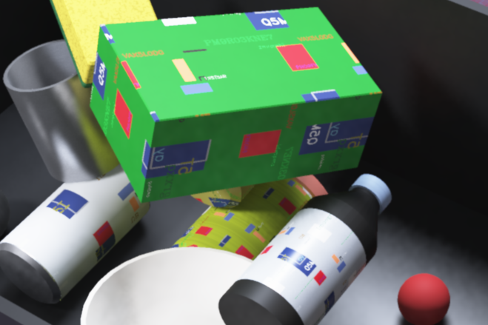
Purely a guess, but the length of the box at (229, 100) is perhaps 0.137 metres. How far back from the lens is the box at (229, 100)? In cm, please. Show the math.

True size ≈ 19.9 cm
Edges: (95, 115), (381, 93)
Size in pixels = sqrt((381 - 95)^2 + (115 - 93)^2) = 287 px
Focal length ≈ 1140 px
Distance = focal length * true size / size in pixels = 1140 * 19.9 / 287 = 79.0 cm
